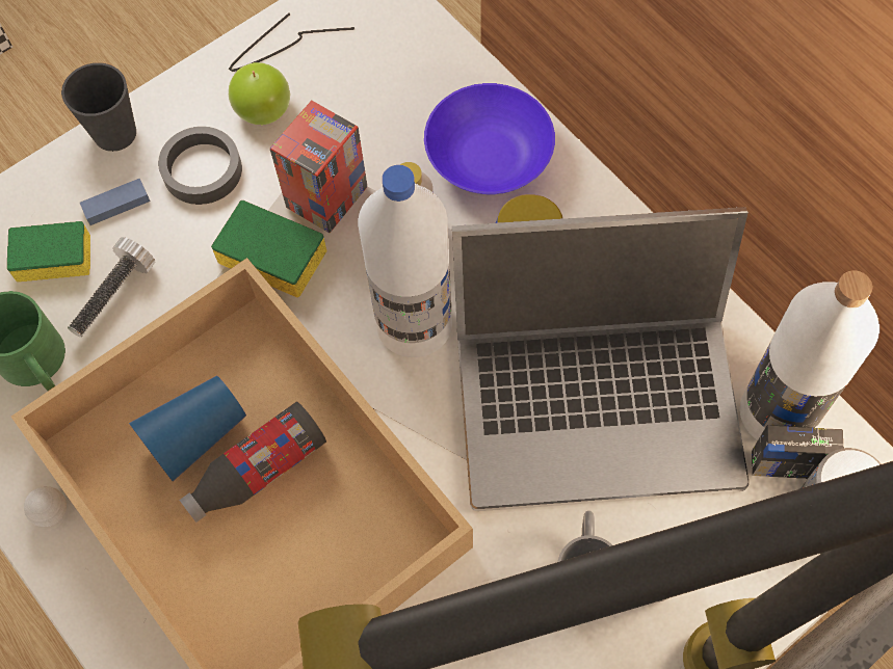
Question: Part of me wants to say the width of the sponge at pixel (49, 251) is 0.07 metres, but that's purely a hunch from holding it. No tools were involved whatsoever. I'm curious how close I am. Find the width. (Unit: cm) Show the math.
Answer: Distance from the camera ≈ 142.7 cm
Edges: (45, 225), (50, 278)
Span in the image = √((50 - 45)² + (278 - 225)²) = 53 px
Focal length ≈ 1230 px
True span = distance from the camera · span in the image / focal length = 142.7 · 53 / 1230 = 6.1 cm
